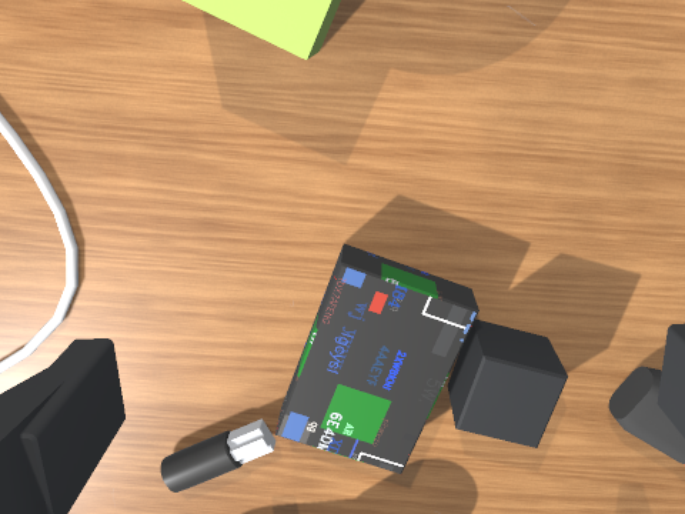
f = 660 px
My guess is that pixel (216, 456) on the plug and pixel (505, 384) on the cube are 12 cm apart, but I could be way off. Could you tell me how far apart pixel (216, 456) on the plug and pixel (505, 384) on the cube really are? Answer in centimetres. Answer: 11.6 cm
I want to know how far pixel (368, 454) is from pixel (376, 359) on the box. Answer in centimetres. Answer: 4.1 cm
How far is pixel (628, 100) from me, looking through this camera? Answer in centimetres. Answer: 21.6 cm
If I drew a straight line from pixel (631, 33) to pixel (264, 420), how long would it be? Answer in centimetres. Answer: 19.6 cm
